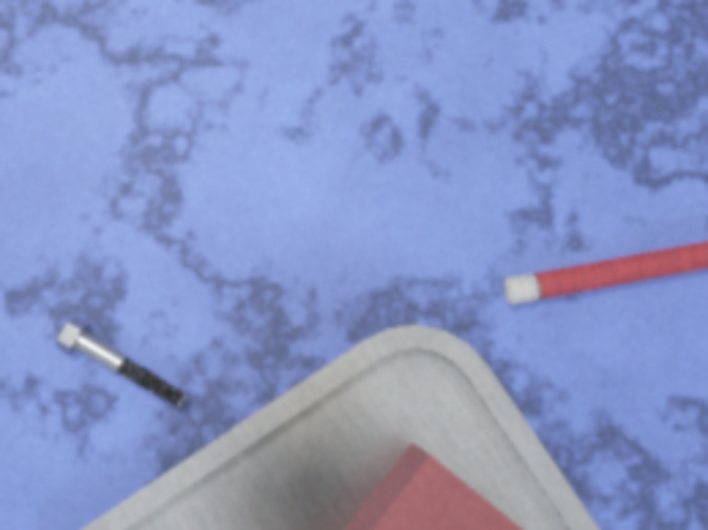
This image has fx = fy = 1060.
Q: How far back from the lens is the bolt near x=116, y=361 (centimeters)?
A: 30.1 cm.
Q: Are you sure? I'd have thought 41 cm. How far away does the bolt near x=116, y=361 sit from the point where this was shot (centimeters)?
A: 30.1 cm.
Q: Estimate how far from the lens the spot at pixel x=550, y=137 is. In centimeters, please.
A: 32.1 cm.
